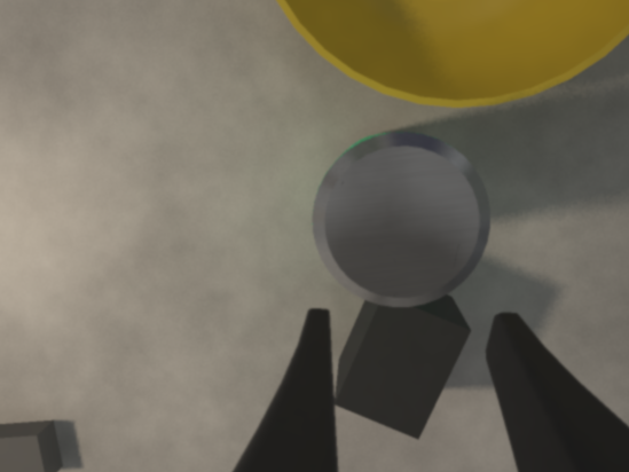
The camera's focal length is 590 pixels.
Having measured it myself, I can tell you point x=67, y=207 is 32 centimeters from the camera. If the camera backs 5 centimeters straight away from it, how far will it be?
That comes to 37 centimeters.
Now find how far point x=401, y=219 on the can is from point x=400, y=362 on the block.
10.9 centimeters
